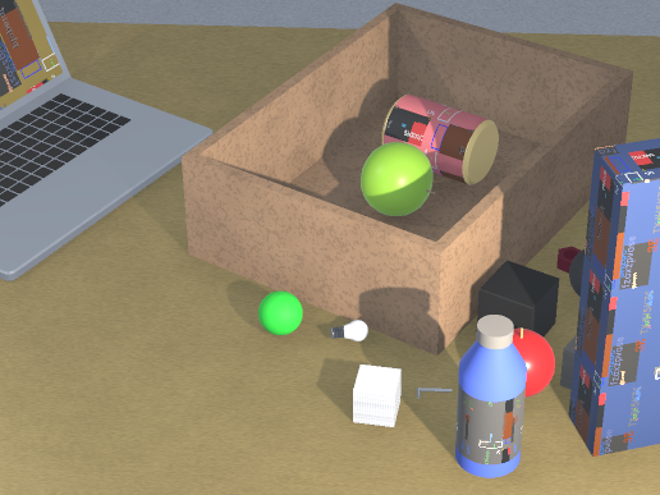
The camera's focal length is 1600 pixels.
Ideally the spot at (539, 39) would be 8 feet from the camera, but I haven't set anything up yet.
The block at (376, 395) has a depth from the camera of 5 feet.
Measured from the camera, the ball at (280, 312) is 5 feet away.
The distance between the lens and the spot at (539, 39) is 7 feet.
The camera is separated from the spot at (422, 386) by 5 feet.
